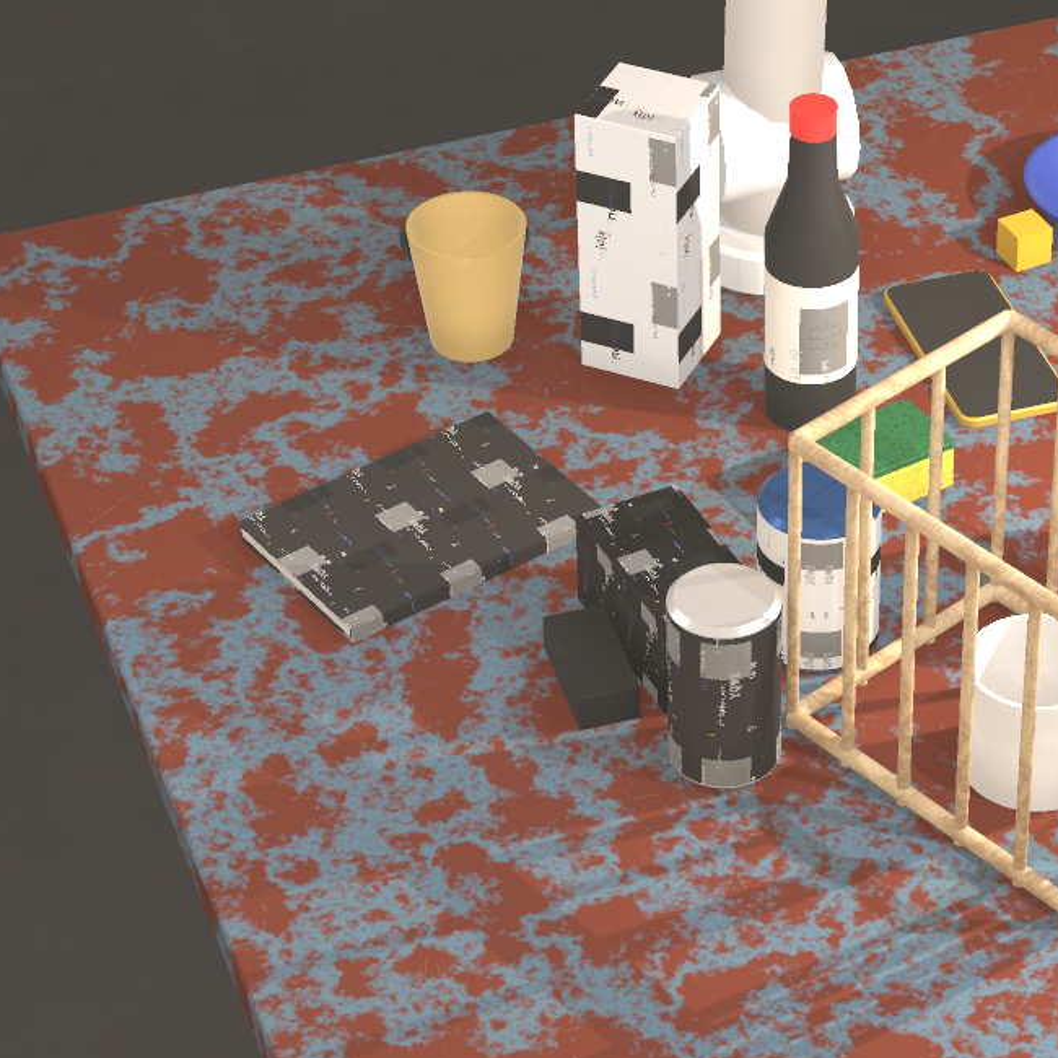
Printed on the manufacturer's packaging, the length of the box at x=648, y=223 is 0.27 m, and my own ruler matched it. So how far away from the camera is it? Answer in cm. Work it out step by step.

Real size ~ 27.0 cm (as stated)
Endpoints: (647, 69), (647, 380)
Size in pixels = 380 - 69 = 311 px
Focal length ~ 3960 px
Depth = focal length * real size / size in pixels = 3960 * 27.0 / 311 = 343.8 cm
